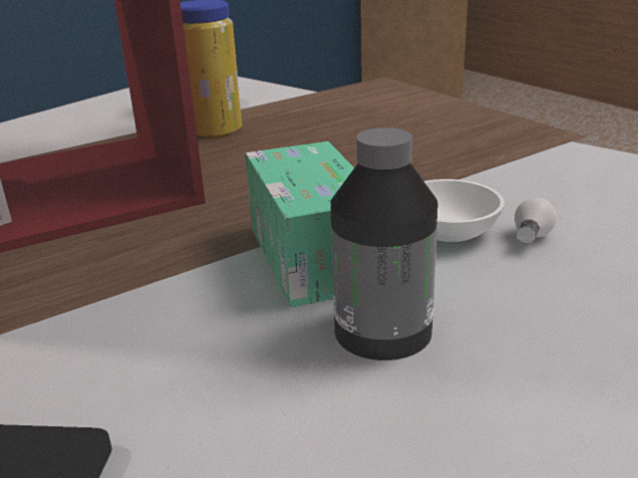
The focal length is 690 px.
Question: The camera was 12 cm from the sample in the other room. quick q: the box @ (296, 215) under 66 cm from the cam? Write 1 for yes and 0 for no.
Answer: 1

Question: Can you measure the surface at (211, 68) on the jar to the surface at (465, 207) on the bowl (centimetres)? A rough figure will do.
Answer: roughly 32 cm

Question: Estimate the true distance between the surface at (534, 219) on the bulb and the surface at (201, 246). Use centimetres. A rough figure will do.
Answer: roughly 25 cm

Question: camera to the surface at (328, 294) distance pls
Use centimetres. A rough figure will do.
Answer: roughly 46 cm

